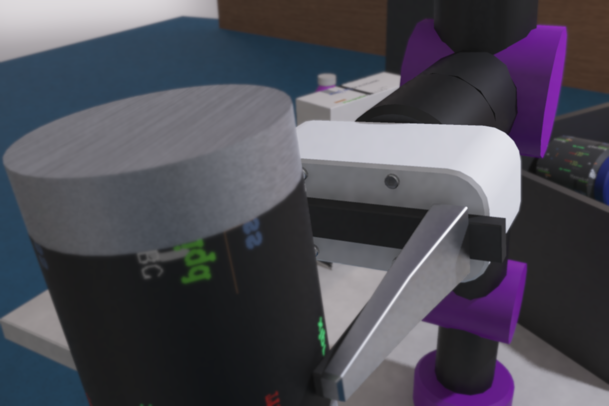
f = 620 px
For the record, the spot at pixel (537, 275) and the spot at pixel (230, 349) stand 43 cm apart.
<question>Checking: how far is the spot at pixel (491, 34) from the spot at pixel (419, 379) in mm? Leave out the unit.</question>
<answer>261</answer>
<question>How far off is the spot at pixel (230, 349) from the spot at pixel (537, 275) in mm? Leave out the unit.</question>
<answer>430</answer>
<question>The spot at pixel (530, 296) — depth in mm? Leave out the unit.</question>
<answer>487</answer>
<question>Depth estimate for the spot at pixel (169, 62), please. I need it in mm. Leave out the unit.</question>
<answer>3530</answer>
